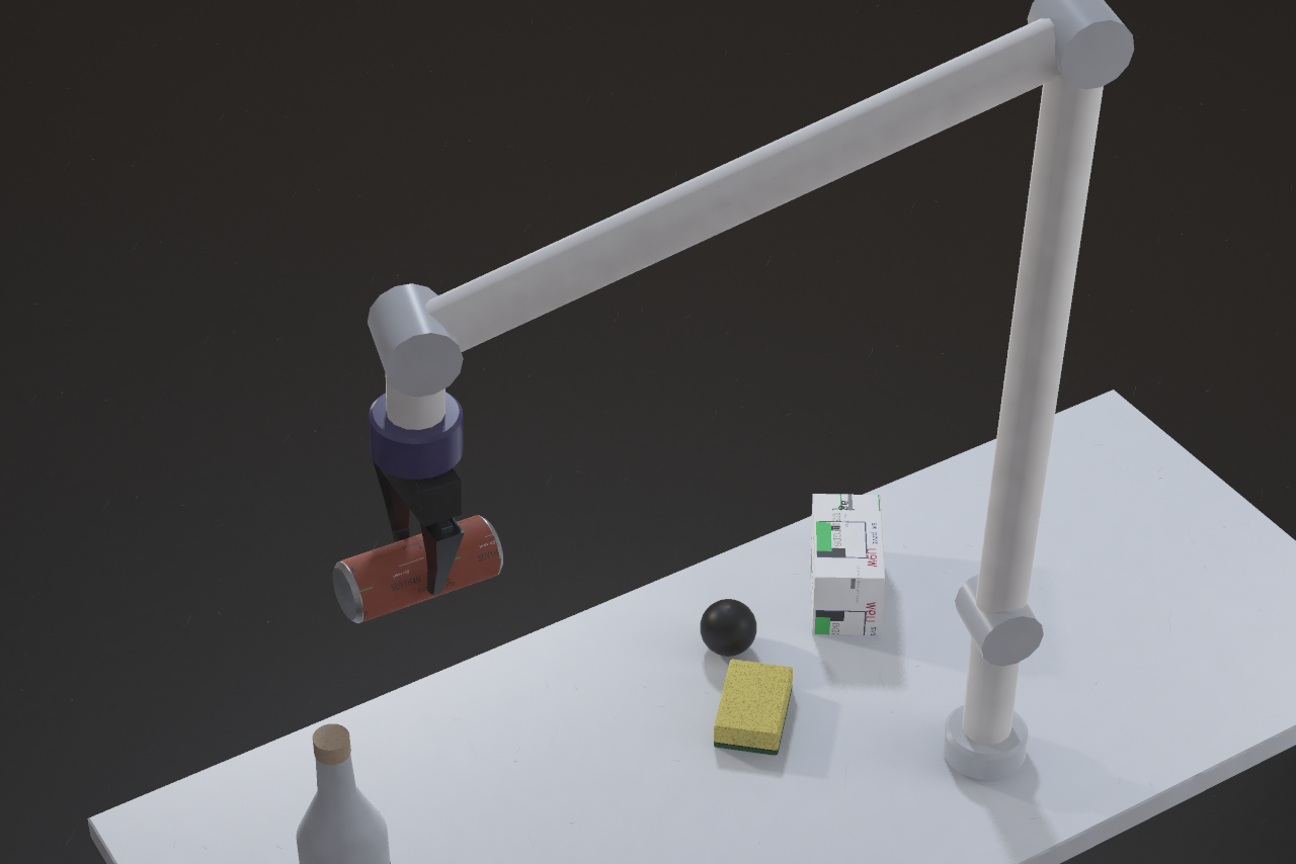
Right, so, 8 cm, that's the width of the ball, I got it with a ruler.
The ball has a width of 8 cm.
